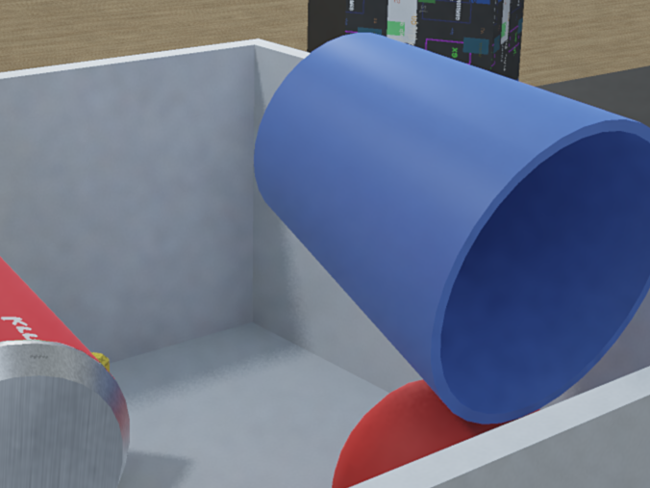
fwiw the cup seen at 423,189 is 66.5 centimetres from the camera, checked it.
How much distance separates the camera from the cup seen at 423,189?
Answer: 66.5 centimetres
